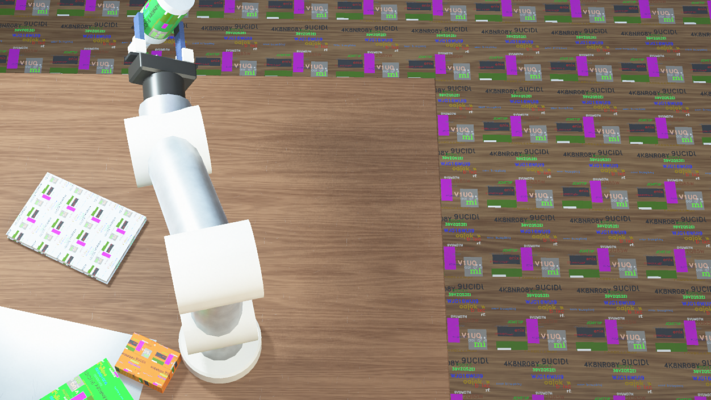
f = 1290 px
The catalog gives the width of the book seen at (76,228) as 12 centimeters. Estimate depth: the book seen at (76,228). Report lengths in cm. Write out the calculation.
Real span = 12.0 cm, as given
Edges: (59, 262), (92, 192)
Apparent span = √((92 − 59)² + (262 − 192)²) = 77 px
Distance = focal length × real span / apparent span = 1290 × 12.0 / 77 = 201.0 cm
